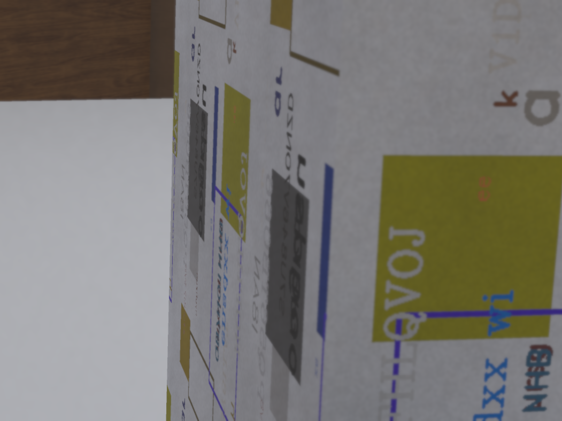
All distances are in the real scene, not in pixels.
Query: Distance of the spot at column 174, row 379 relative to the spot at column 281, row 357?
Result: 13.9 centimetres.
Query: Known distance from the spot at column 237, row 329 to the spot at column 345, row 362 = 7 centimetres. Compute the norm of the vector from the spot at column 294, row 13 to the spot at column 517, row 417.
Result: 7.4 centimetres.
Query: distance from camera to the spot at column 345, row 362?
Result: 18.6 centimetres.
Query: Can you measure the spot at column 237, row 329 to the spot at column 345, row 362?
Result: 7 centimetres.
